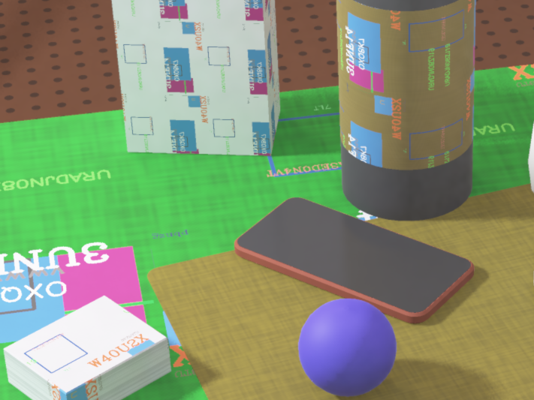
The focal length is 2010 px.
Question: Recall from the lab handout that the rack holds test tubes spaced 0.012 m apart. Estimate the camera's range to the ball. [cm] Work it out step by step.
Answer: Actual size ≈ 5.5 cm
Edges: (299, 347), (396, 347)
Apparent size = 396 - 299 = 97 px
Distance from the camera = focal length · actual size / apparent size = 2010 · 5.5 / 97 = 114.0 cm
